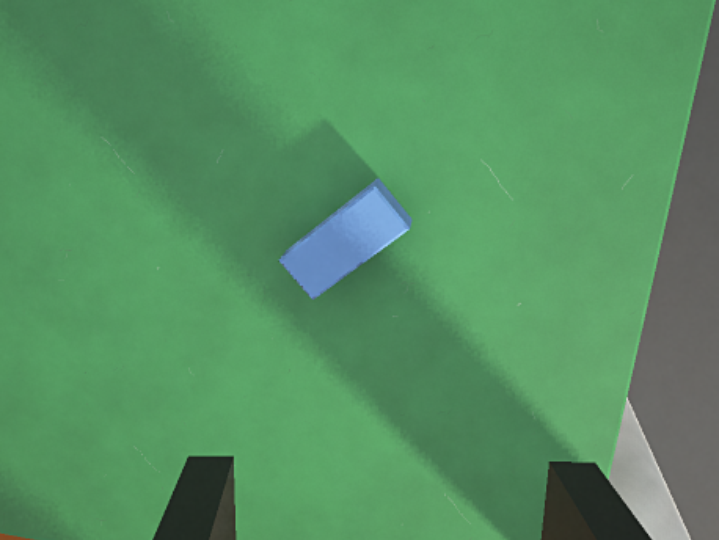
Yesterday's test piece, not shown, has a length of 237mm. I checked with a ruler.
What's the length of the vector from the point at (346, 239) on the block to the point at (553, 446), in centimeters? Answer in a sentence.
The segment joining the point at (346, 239) on the block and the point at (553, 446) has a length of 17.2 centimeters.
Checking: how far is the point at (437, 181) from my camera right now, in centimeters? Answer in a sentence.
The z-distance from the camera to the point at (437, 181) is 32.5 centimeters.
